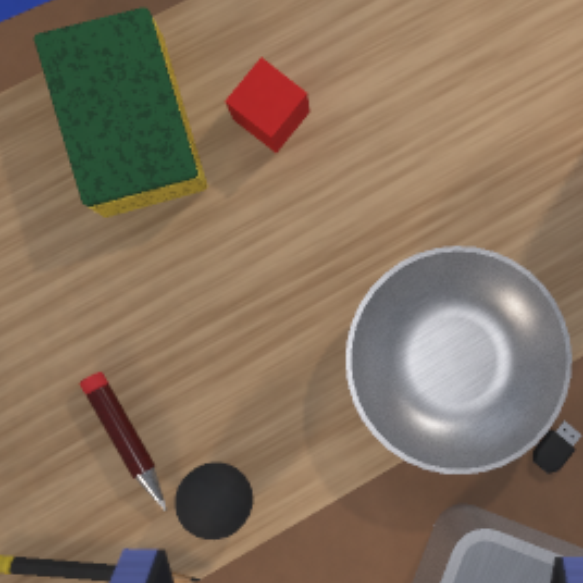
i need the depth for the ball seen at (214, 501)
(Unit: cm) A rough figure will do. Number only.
42
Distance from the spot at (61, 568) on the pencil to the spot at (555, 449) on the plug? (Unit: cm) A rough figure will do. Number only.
29
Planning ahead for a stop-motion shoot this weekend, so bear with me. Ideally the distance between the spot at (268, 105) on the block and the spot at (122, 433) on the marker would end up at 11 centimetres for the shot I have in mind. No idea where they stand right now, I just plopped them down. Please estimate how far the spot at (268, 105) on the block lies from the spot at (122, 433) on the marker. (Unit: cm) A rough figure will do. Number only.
20
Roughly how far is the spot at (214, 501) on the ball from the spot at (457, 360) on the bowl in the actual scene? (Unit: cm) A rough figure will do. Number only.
16
